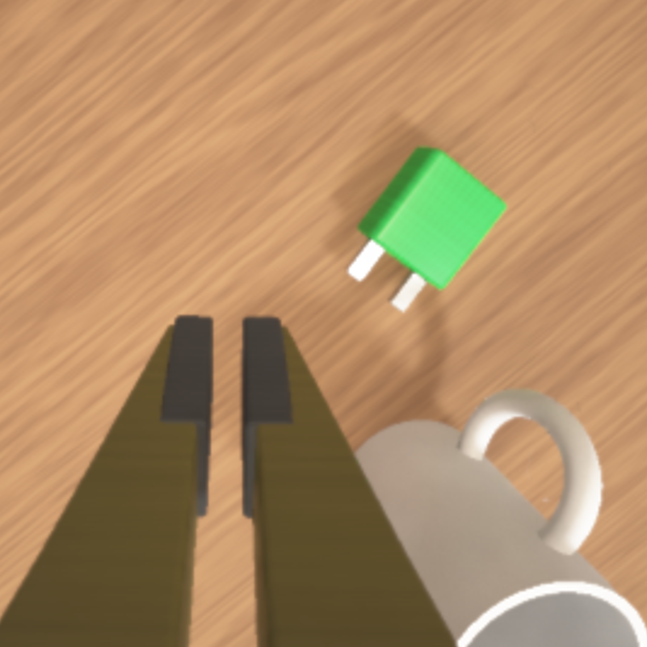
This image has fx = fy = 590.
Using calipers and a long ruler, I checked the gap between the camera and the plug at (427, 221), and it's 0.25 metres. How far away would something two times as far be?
0.5 metres
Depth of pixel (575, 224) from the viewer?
0.296 metres
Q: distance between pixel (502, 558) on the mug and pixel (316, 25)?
0.207 metres
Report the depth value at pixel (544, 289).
0.303 metres
